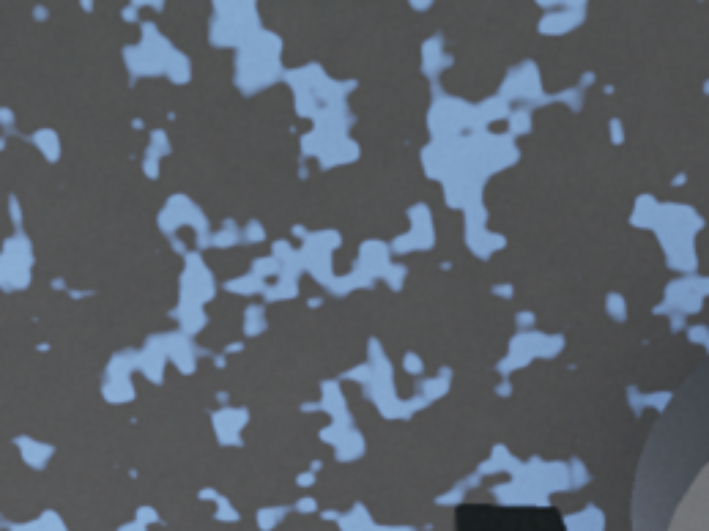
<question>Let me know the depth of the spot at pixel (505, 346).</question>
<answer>~241 mm.</answer>
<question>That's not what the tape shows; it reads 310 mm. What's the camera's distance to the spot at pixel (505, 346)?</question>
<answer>310 mm.</answer>
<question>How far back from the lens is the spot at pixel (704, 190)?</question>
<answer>~293 mm.</answer>
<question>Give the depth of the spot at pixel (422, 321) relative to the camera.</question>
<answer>~308 mm.</answer>
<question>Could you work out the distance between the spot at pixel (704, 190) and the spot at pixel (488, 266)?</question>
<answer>~49 mm.</answer>
